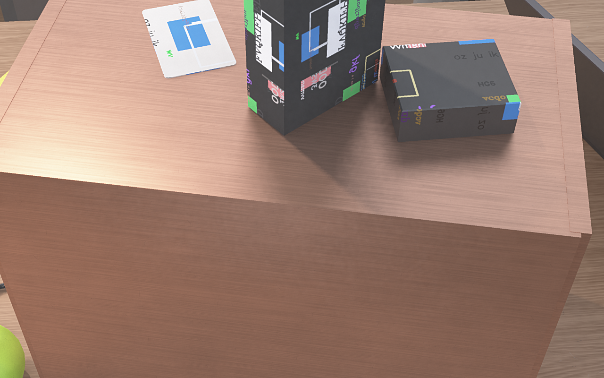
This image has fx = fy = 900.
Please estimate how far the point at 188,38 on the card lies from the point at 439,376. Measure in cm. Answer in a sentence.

From the point at 188,38 on the card to the point at 439,376 it is 32.1 cm.

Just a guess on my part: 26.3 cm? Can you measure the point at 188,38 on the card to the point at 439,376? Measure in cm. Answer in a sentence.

From the point at 188,38 on the card to the point at 439,376 it is 32.1 cm.

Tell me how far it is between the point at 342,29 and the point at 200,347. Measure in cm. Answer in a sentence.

From the point at 342,29 to the point at 200,347 it is 27.9 cm.

